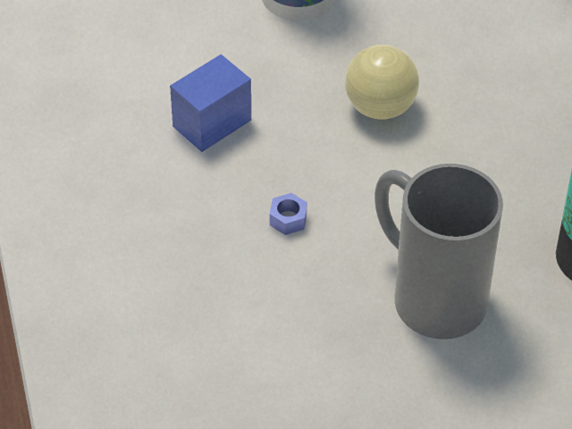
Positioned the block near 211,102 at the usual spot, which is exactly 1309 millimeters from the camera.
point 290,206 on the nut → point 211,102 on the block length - 97 millimeters.
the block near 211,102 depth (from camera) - 1309 millimeters.
